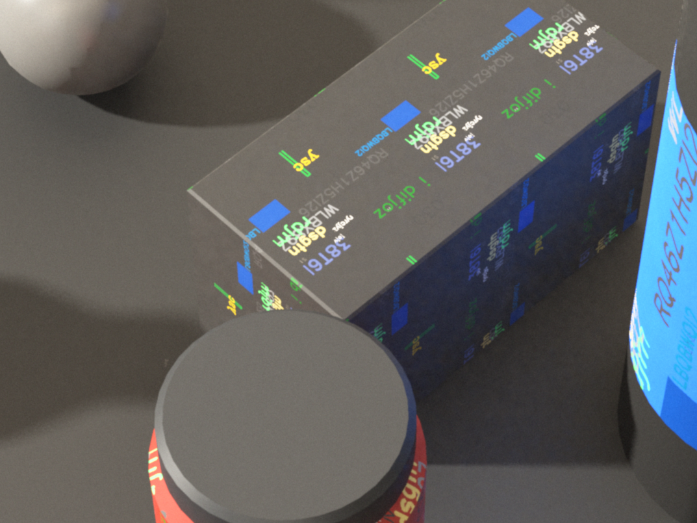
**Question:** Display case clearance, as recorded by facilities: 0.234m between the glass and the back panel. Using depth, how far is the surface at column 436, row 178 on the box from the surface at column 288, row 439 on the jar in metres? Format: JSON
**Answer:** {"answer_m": 0.122}

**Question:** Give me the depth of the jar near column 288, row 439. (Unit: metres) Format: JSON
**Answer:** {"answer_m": 0.547}

